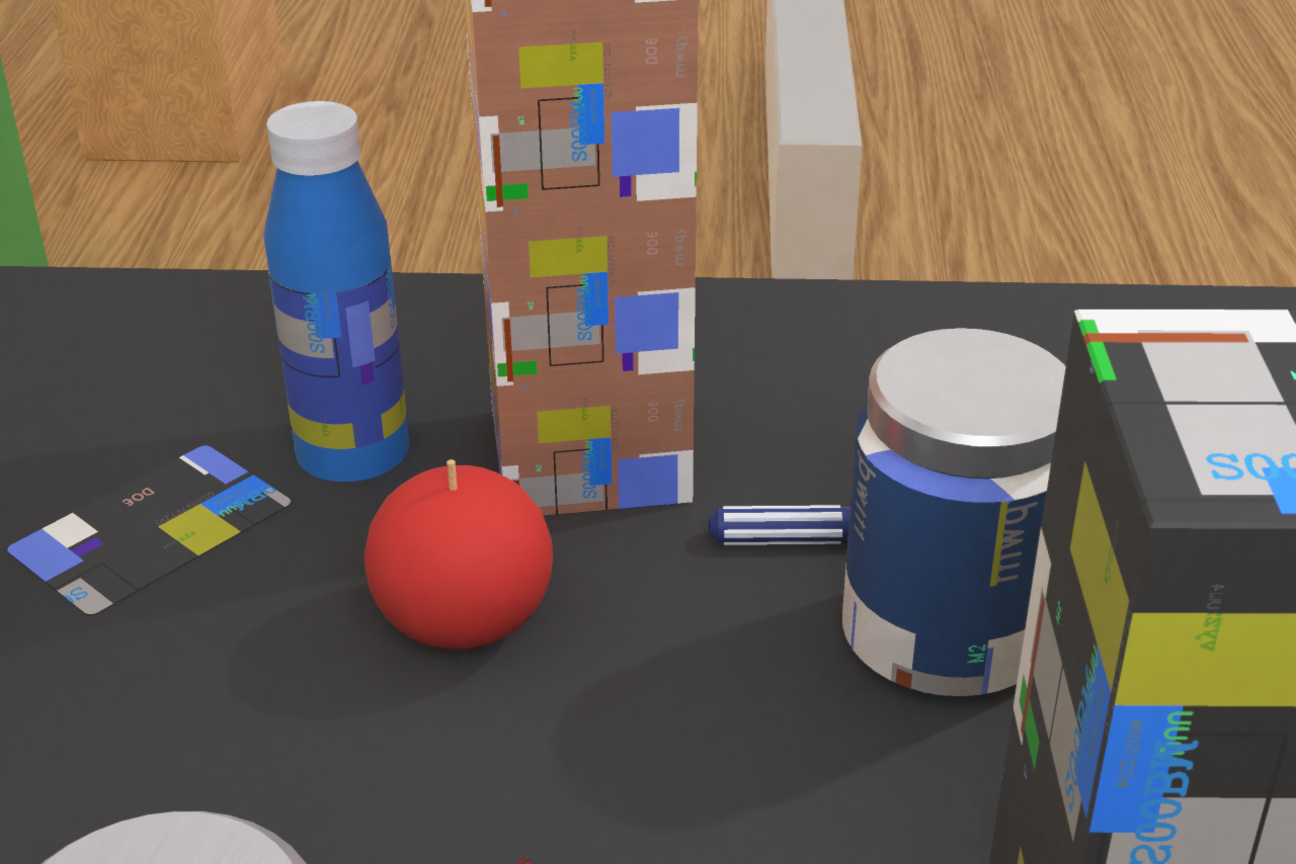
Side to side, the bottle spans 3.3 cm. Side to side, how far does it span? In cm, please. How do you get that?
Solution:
Actual size ≈ 3.3 cm (as stated)
Answer: 3.3 cm
